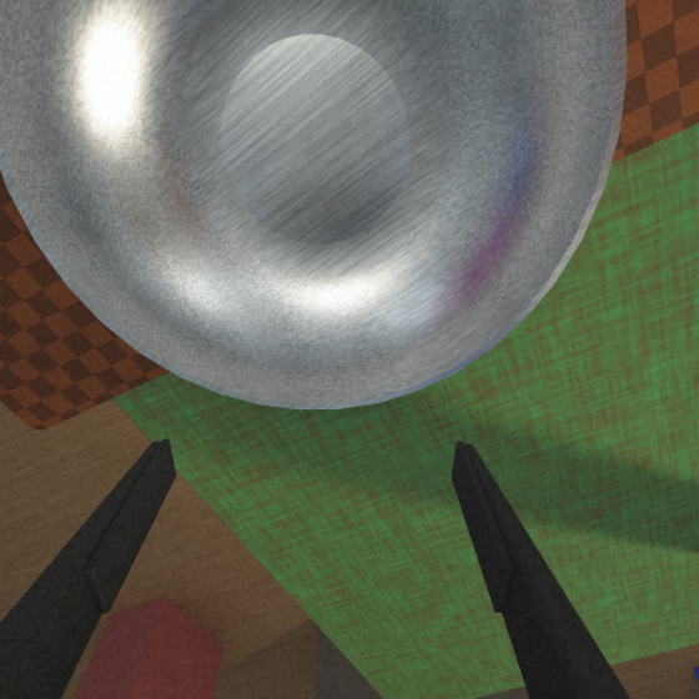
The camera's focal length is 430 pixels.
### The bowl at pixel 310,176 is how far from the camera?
Estimated at 18.5 cm.

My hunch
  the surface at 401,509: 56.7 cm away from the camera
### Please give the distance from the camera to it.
Somewhere near 29.4 cm.

